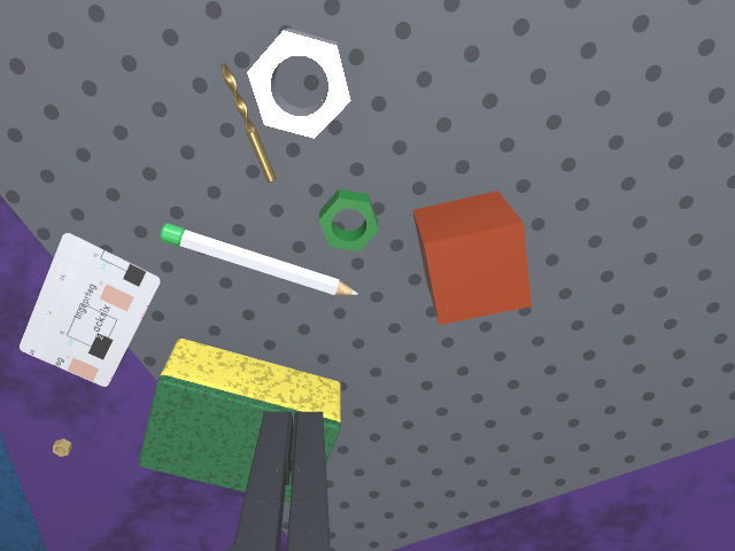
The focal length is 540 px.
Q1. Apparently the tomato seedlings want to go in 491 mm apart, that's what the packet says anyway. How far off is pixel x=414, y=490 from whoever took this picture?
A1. 365 mm

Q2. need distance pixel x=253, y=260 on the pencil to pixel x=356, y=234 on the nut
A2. 54 mm

